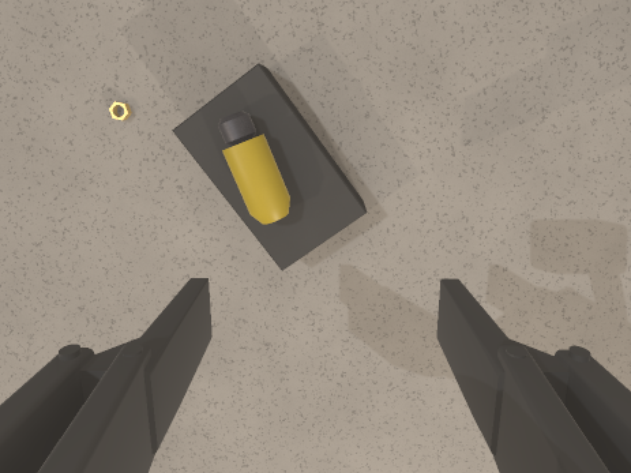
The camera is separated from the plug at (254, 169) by 20 cm.
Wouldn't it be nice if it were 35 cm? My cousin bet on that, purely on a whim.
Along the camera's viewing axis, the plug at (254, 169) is 20 cm out.
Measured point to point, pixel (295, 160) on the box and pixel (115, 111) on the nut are 11 cm apart.
